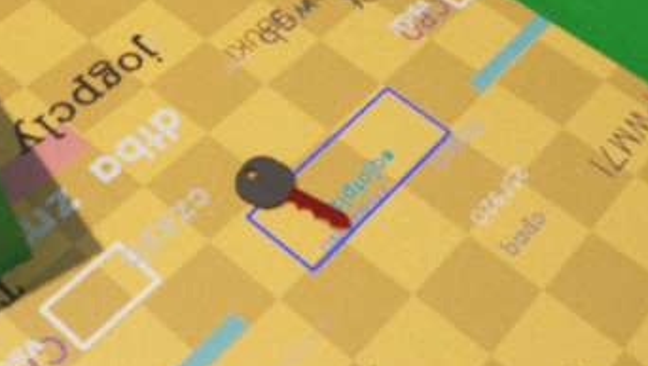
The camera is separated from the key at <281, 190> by 27.8 cm.
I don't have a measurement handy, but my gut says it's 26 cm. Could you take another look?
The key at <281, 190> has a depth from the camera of 27.8 cm.
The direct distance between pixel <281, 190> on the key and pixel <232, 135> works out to 2.9 cm.
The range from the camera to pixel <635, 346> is 26.2 cm.
